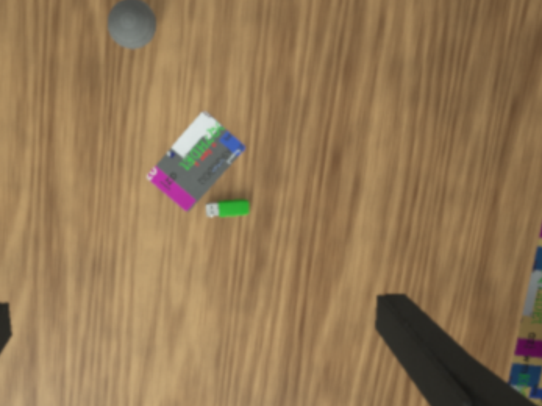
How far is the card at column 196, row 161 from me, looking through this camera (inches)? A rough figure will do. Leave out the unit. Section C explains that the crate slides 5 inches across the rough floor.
16
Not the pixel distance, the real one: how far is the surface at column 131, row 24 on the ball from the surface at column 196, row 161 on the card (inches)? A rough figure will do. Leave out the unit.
6
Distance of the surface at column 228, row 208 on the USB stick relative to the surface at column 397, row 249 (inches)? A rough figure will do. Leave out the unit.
7
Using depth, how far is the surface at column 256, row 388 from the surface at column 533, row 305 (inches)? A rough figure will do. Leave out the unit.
55
